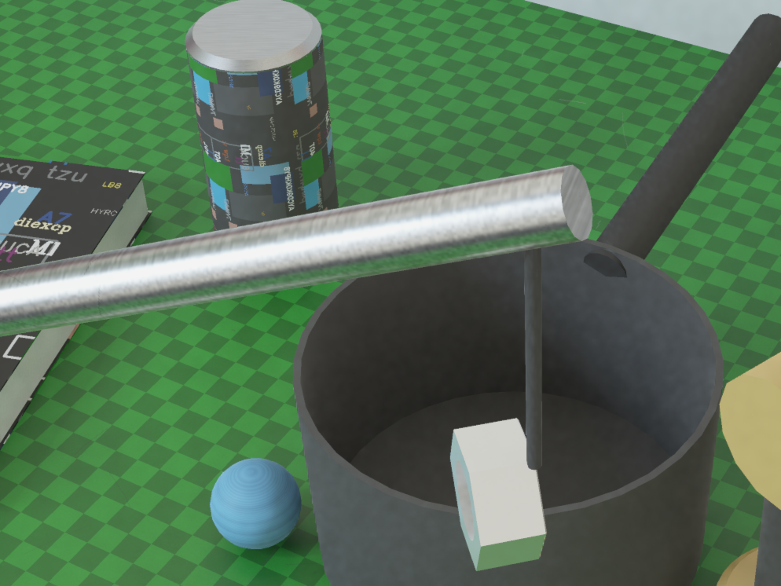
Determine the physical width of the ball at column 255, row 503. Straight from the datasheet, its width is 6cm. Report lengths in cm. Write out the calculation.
Actual size ≈ 6.0 cm (as stated)
Answer: 6.0 cm
